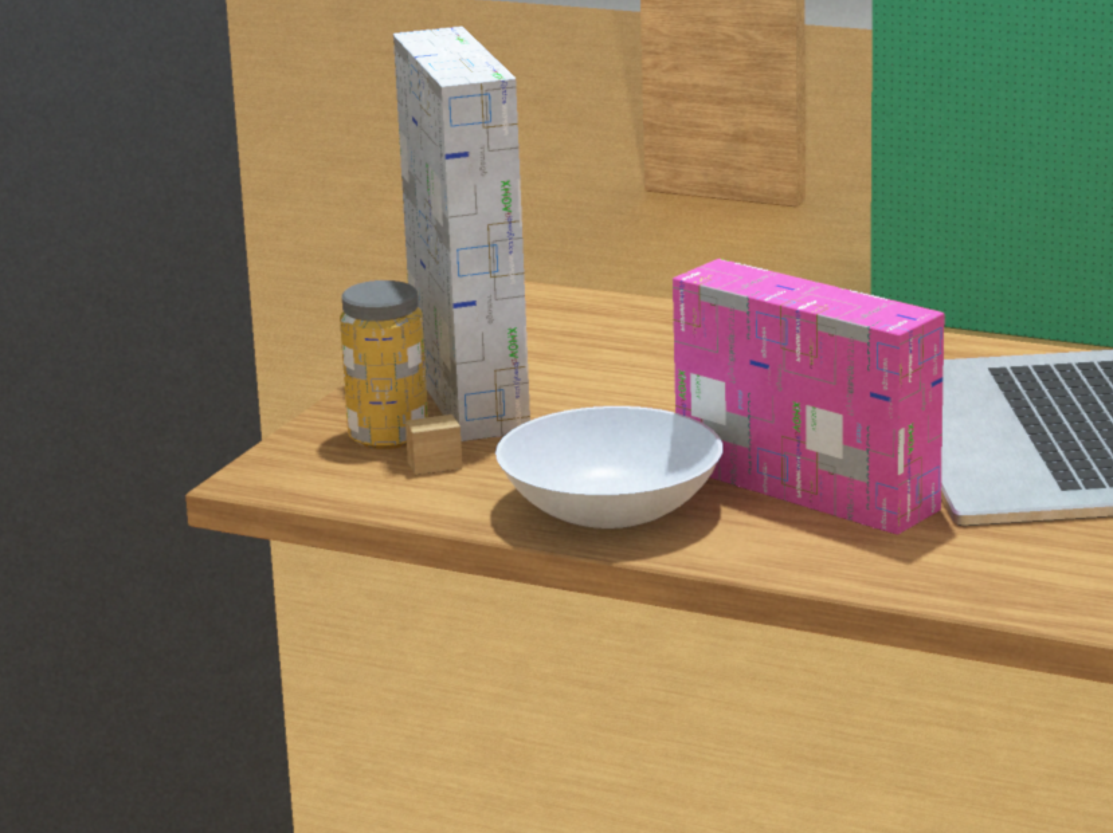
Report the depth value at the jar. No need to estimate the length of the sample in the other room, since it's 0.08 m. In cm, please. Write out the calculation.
True span: about 13.8 cm
Edges: (379, 280), (388, 448)
Apparent span = sqrt((388 - 379)^2 + (448 - 280)^2) = 168 px
Focal length: about 2750 px
Distance from the camera = focal length * true span / apparent span = 2750 * 13.8 / 168 = 225.9 cm
